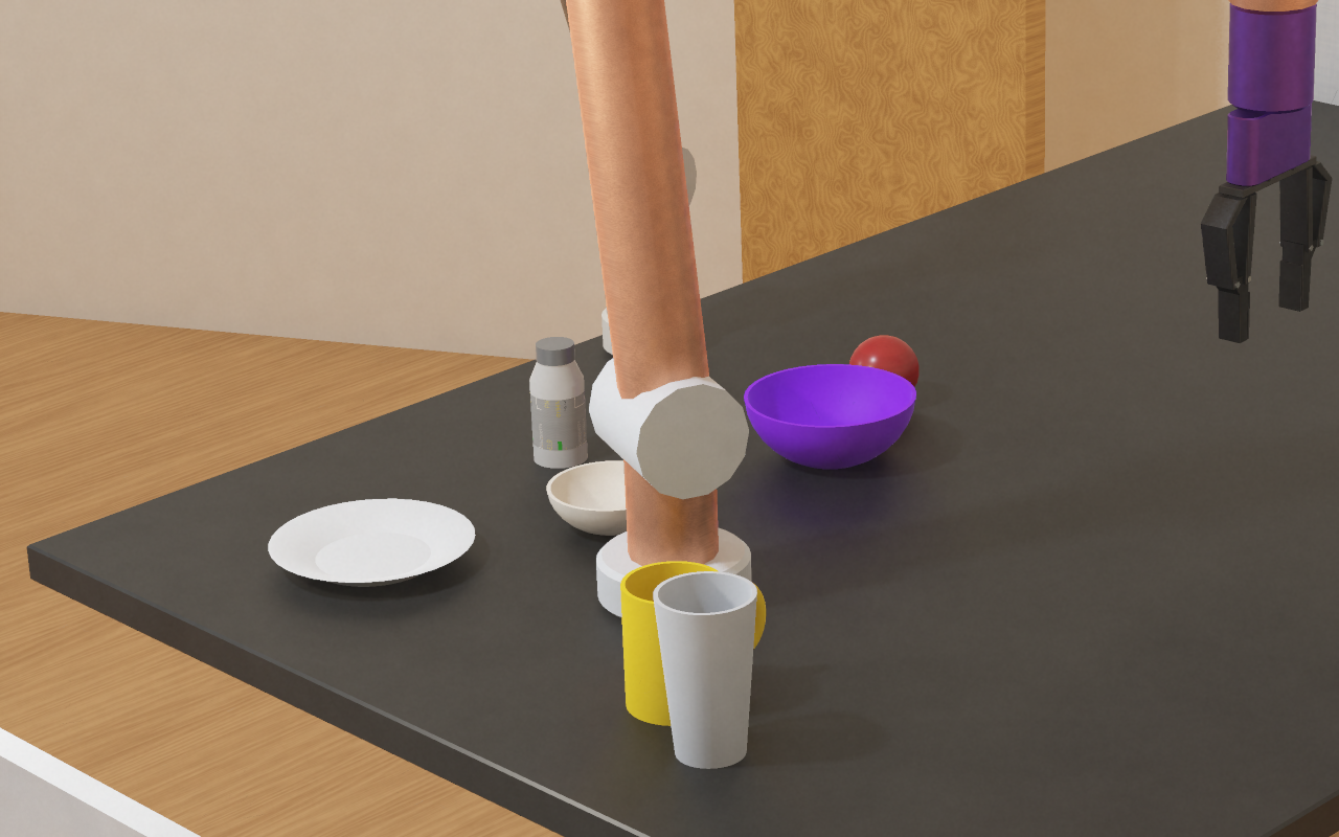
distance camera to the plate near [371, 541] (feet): 8.1
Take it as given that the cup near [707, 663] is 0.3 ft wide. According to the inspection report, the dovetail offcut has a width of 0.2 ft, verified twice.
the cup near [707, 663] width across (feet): 0.3
